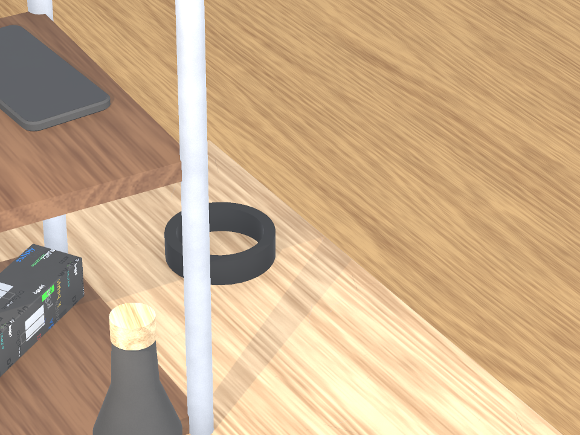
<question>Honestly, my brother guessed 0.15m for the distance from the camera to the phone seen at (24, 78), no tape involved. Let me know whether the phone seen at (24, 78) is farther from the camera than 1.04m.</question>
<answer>Yep.</answer>
